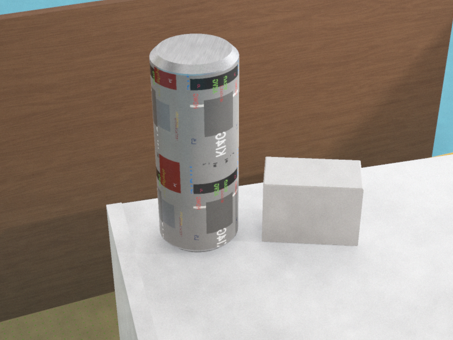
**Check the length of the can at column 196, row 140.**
13.9 cm

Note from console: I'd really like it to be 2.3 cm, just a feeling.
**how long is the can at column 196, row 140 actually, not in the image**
13.9 cm

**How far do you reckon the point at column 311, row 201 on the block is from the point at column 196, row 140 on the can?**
9 cm

